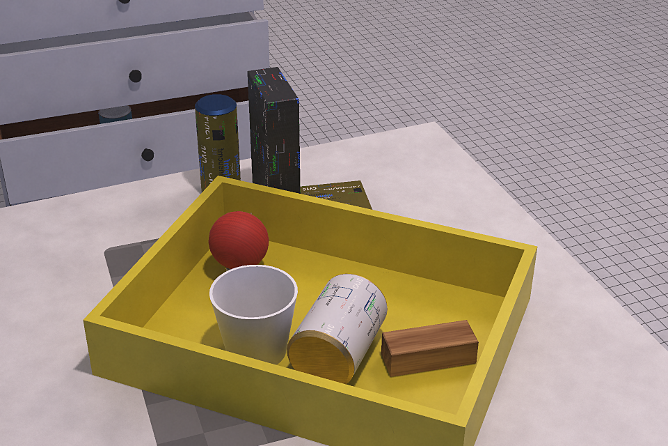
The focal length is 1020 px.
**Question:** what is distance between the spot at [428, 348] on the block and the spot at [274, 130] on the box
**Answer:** 12.9 inches.

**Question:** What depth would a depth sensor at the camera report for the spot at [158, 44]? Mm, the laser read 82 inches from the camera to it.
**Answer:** 82 inches.

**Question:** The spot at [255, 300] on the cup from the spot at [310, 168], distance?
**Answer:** 13.2 inches.

